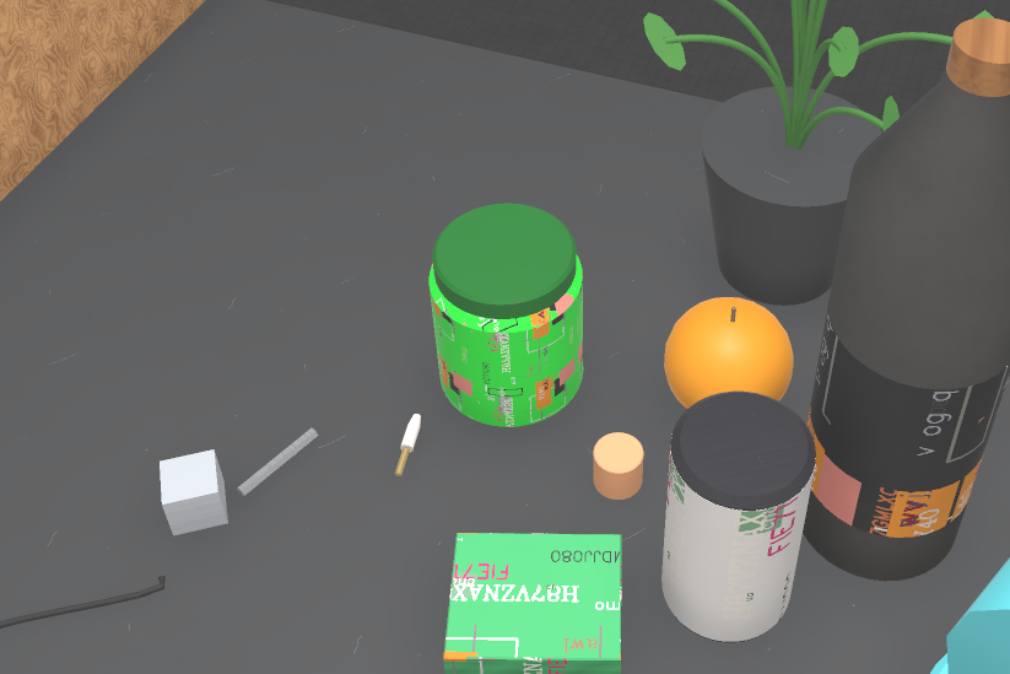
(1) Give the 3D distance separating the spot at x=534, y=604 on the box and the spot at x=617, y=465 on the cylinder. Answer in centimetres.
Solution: About 9.4 cm
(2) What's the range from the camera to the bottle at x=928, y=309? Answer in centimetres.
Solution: About 55.5 cm
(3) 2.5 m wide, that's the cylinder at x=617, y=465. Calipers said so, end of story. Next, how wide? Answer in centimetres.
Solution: That 2.5 m doesn't fit this picture. I'd estimate 2.5 cm.
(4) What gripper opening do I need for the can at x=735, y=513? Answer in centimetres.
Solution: About 6.3 cm
